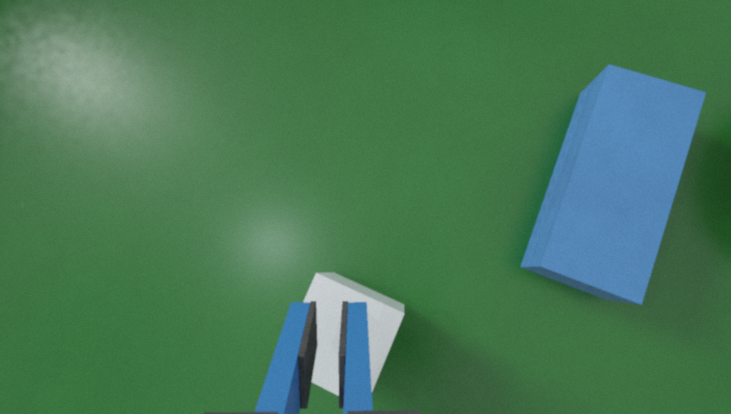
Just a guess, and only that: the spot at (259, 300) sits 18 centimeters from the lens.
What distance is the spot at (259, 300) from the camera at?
21.8 centimeters

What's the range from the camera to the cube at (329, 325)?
17 centimeters

